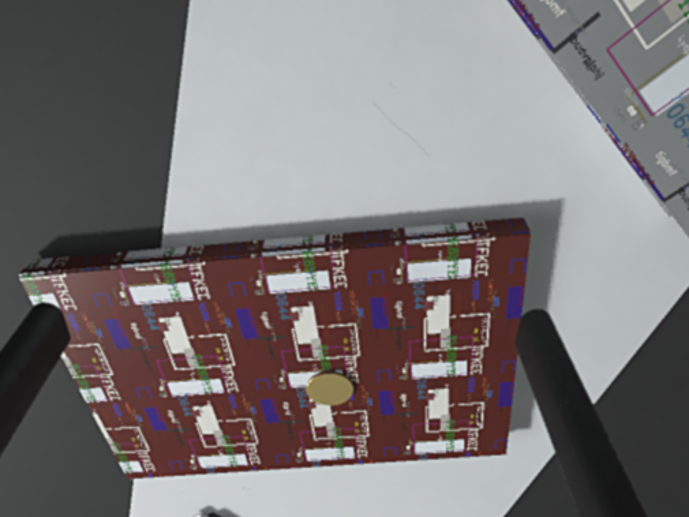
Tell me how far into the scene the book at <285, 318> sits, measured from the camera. 24.2 centimeters.
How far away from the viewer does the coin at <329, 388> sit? 26.4 centimeters.
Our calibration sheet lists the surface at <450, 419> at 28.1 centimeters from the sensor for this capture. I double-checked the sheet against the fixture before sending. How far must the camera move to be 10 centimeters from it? 18.1 centimeters.
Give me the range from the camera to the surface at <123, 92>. 19.8 centimeters.
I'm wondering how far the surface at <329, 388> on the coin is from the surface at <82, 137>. 15 centimeters.
